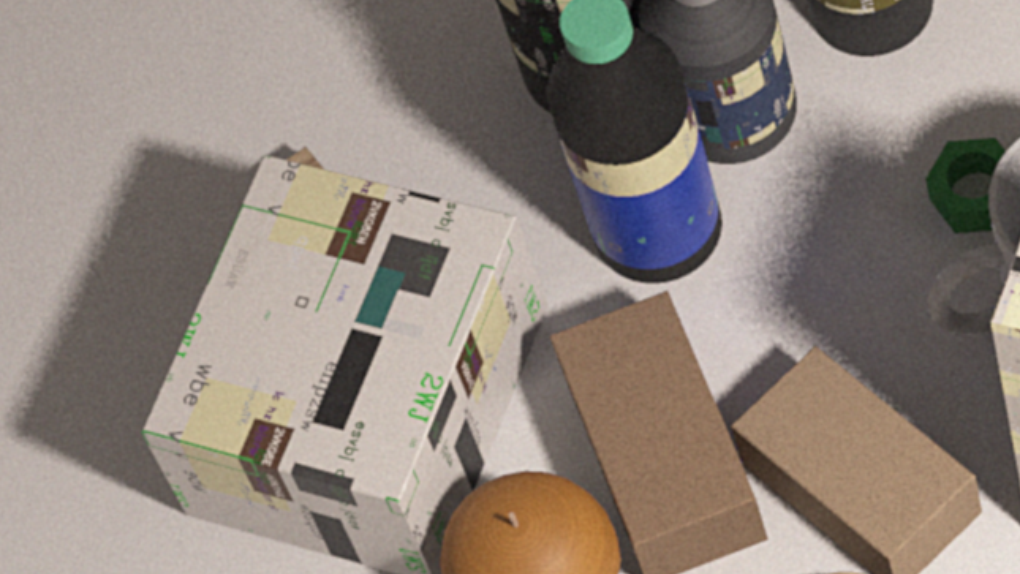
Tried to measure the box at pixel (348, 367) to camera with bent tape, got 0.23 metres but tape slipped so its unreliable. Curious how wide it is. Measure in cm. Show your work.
Depth ≈ 200.1 cm
Edges: (198, 304), (499, 425)
Span in the image = √((499 − 198)² + (425 − 304)²) = 324 px
Focal length ≈ 4350 px
Actual span = depth × span in the image / focal length = 200.1 × 324 / 4350 = 14.9 cm
